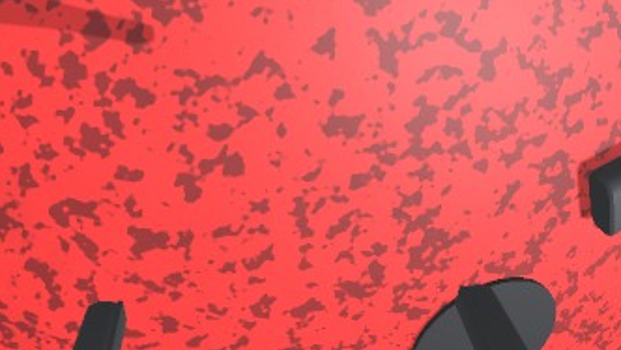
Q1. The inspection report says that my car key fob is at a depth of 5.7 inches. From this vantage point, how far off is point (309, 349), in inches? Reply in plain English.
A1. The distance between the lens and point (309, 349) is 12.4 inches.

